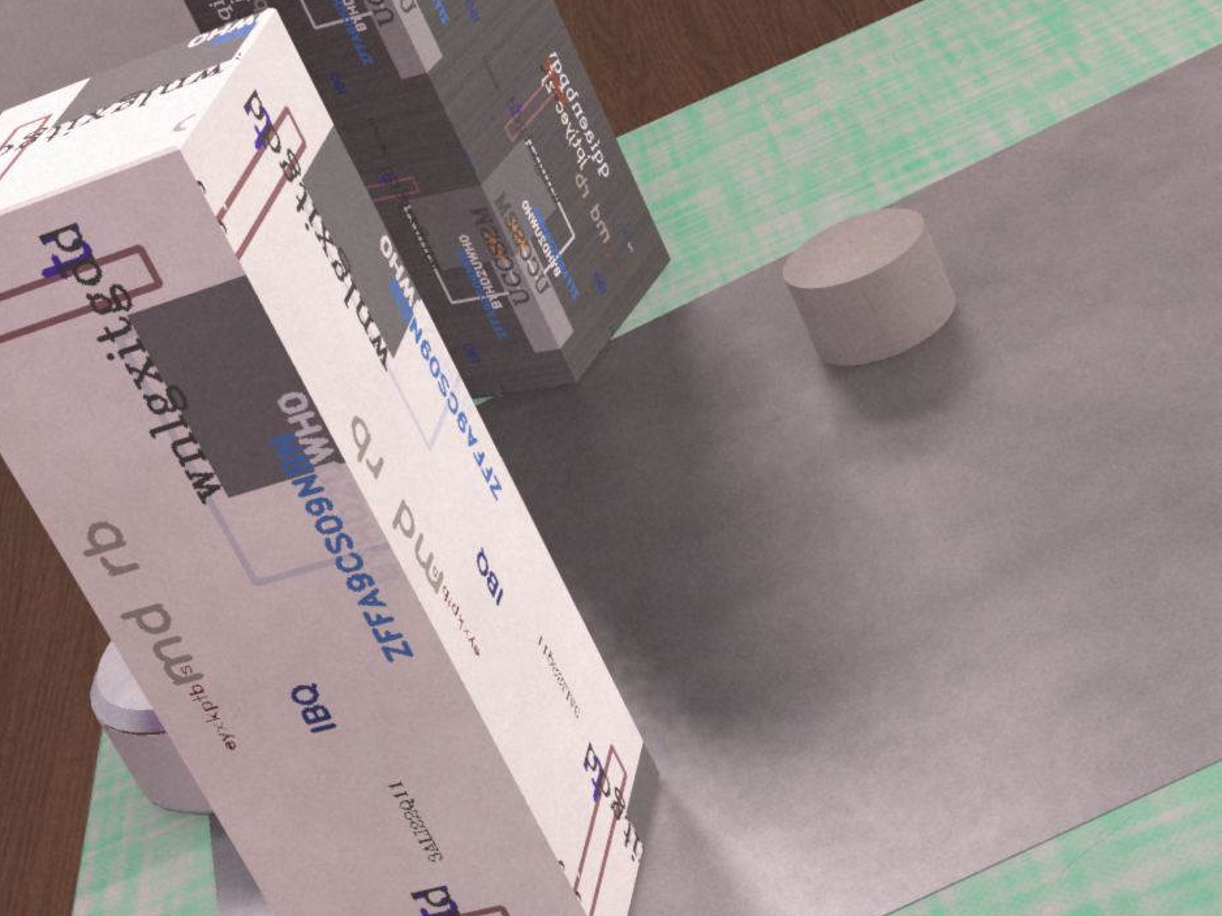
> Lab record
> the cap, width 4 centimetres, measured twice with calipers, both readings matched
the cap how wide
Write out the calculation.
True span = 4.0 cm (given)
There's nothing to calculate: the width is 4.0 cm.
